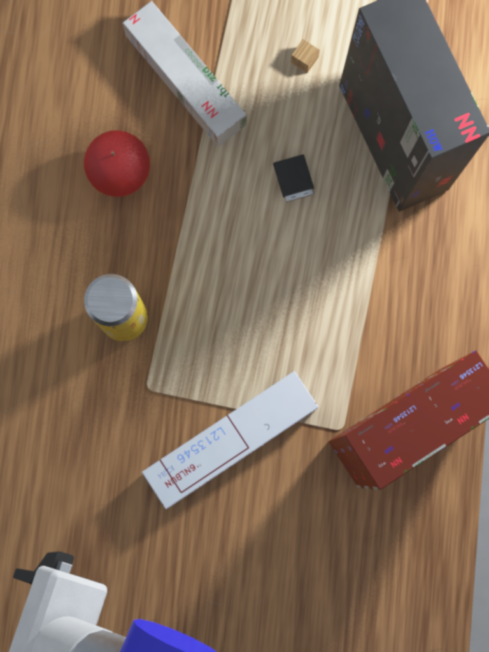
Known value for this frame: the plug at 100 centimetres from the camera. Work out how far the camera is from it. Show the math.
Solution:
Distance = 100.0 cm (given)
Answer: 100.0 cm
